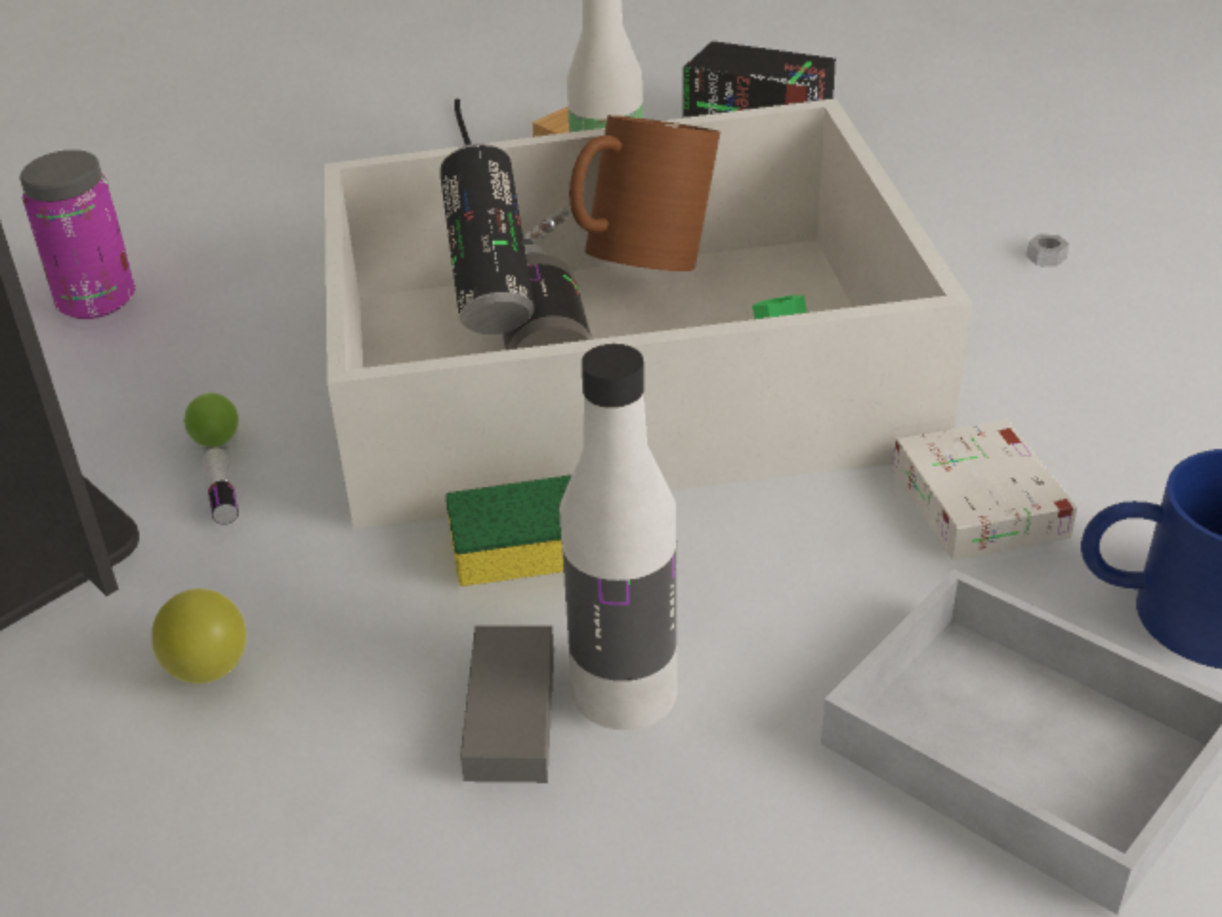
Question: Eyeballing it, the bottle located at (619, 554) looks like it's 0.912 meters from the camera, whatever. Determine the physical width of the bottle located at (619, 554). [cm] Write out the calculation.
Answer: Distance from the camera ≈ 75.7 cm
Edge pixels: (562, 536), (674, 536)
Span in the image = 674 - 562 = 112 px
Focal length ≈ 1480 px
Real span = distance from the camera × span in the image / focal length = 75.7 × 112 / 1480 = 5.7 cm
